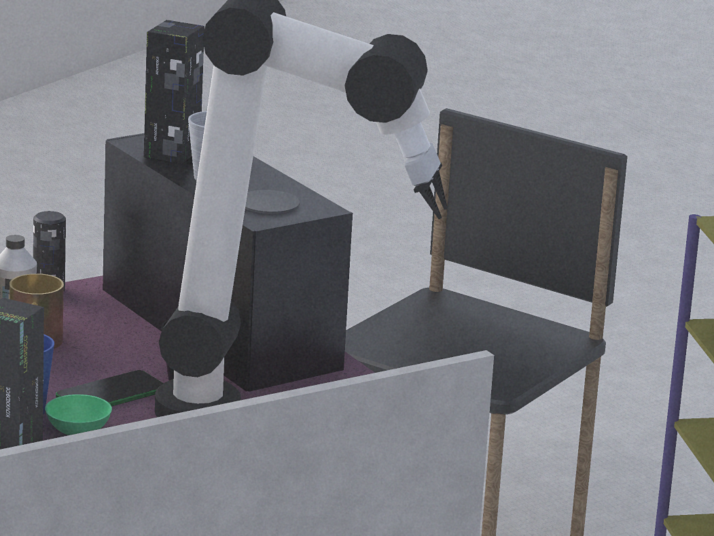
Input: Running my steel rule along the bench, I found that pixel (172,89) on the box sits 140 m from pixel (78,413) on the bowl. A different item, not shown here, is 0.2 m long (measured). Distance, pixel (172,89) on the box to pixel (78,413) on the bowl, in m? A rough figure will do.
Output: Roughly 0.6 m. The 140 m figure must have the wrong number or unit.
